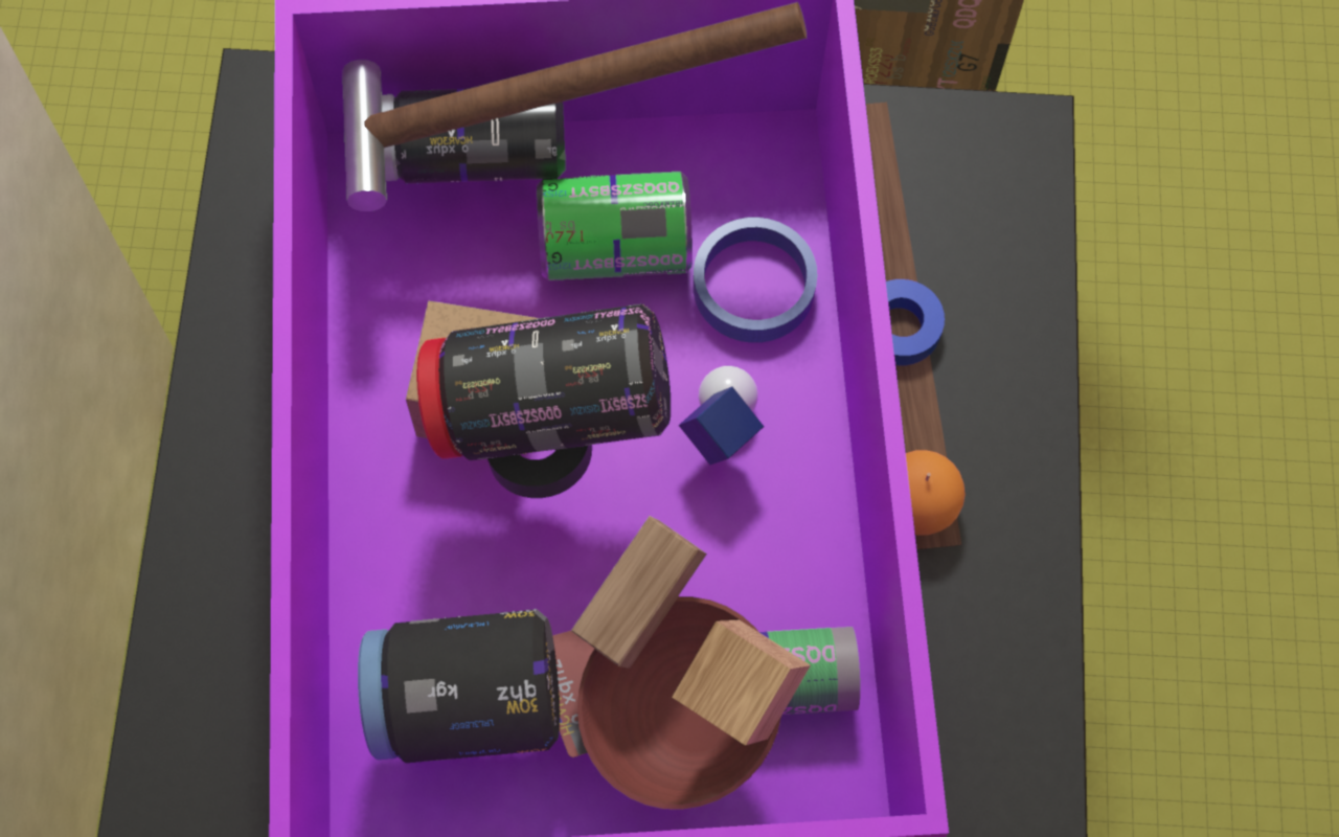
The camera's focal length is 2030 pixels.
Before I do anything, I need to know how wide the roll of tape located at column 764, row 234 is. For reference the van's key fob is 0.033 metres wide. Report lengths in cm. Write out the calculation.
Depth: about 149.3 cm
Opposite edges: (693, 280), (816, 280)
Span in pixels = 816 - 693 = 123 px
Actual span = depth * span in pixels / focal length = 149.3 * 123 / 2030 = 9.0 cm
